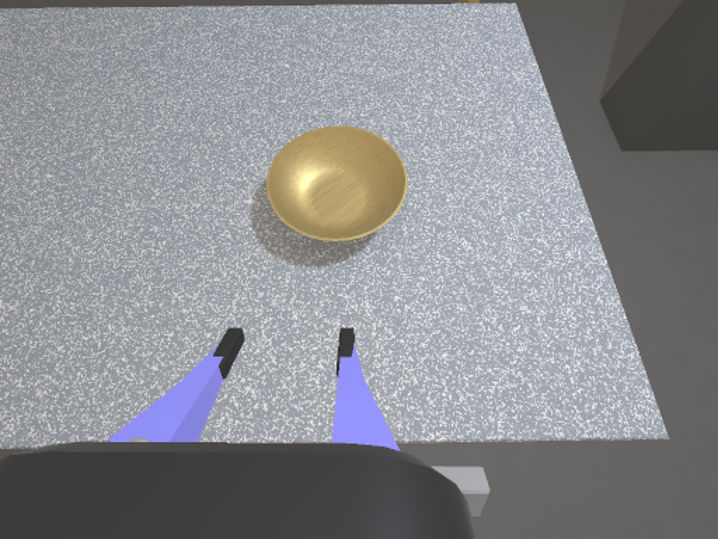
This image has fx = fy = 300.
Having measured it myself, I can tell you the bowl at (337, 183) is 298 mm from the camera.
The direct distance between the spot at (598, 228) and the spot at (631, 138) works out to 376 mm.
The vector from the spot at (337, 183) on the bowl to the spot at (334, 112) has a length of 99 mm.
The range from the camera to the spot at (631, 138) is 1041 mm.
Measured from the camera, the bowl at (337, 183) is 298 mm away.
